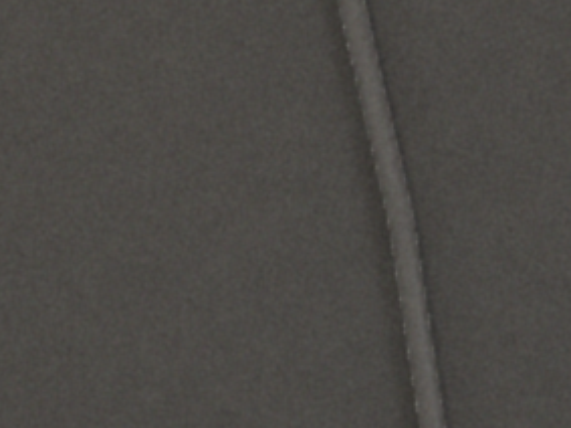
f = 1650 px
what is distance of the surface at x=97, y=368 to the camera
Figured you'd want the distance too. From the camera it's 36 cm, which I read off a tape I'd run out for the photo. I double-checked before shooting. That's 36 cm.
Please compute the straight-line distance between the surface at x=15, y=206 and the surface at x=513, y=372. I get 11.4 cm.
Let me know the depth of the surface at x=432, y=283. It's 35.7 cm away.
